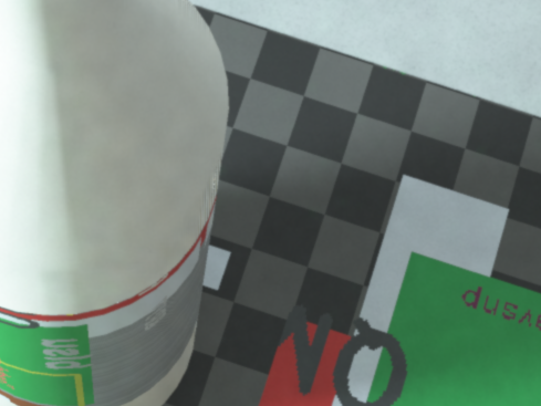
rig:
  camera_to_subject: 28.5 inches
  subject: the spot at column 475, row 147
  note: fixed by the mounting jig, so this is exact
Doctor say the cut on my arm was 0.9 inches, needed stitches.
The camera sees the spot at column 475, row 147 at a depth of 28.5 inches.
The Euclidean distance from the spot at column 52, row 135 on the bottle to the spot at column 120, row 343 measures 5.6 inches.
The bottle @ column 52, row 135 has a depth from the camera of 15.9 inches.
